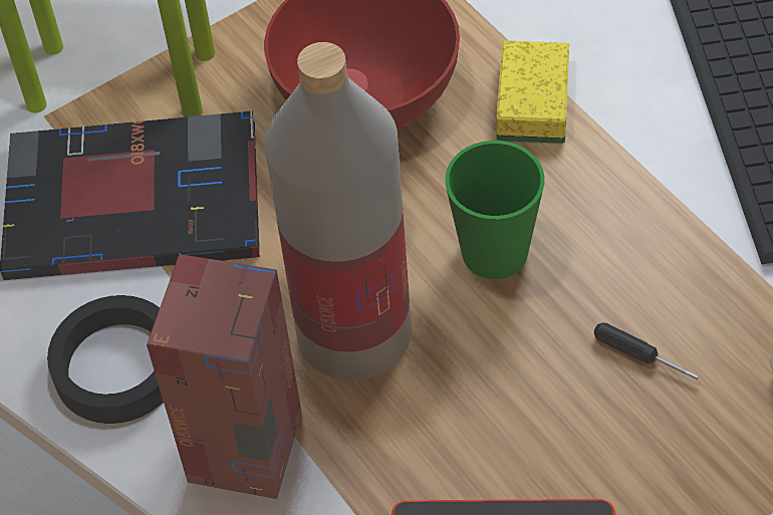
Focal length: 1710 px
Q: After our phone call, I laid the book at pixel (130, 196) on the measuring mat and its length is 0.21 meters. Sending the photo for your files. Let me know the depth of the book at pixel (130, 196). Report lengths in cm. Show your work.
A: True span ≈ 21.0 cm (given)
Endpoints: (4, 206), (256, 183)
Span in pixels = √((256 − 4)² + (206 − 183)²) = 253 px
Depth = focal length × true span / span in pixels = 1710 × 21.0 / 253 = 141.9 cm
